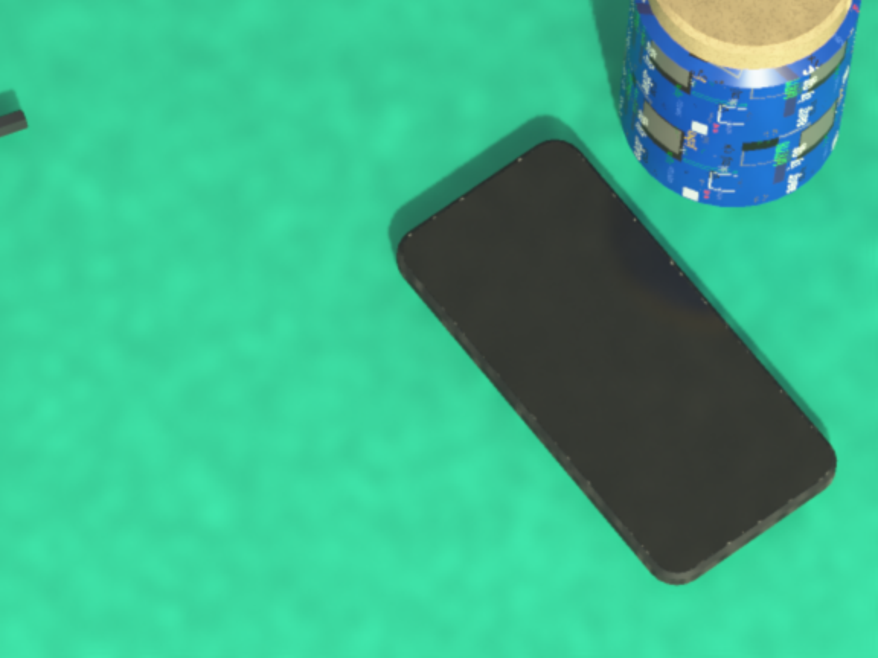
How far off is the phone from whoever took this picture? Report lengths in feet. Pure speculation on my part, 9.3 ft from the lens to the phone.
9.7

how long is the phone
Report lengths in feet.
0.5

